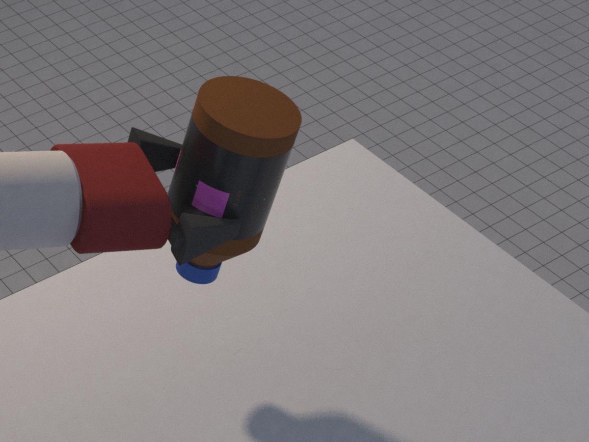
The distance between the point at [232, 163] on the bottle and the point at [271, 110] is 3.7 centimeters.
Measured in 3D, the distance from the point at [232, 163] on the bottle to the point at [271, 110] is 3.7 centimeters.
